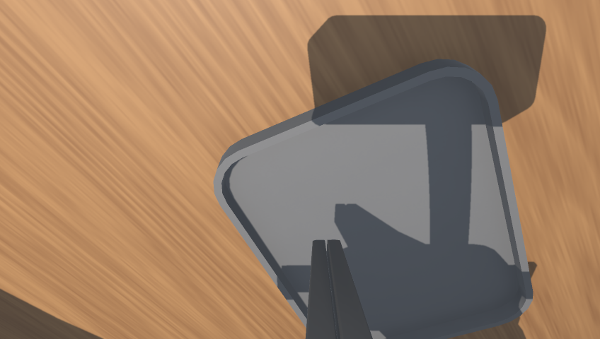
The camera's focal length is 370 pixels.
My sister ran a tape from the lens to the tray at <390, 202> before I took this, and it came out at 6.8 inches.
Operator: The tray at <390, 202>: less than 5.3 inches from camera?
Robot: No.
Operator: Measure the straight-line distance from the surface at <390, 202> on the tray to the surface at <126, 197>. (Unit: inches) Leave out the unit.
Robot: 5
